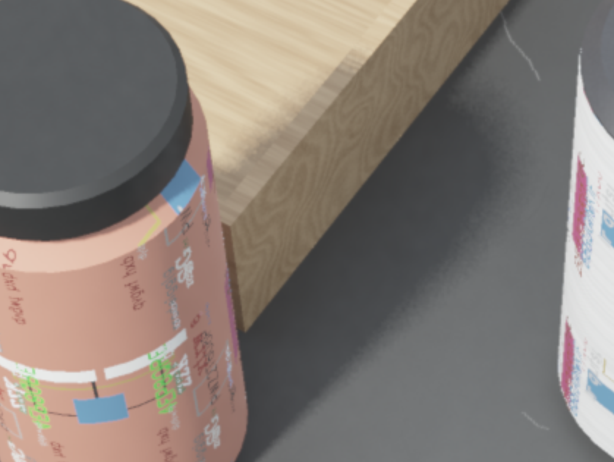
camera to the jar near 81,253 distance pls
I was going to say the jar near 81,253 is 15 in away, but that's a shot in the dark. Approximately 17.6 in.
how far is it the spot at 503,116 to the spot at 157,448 Approximately 6.2 in.
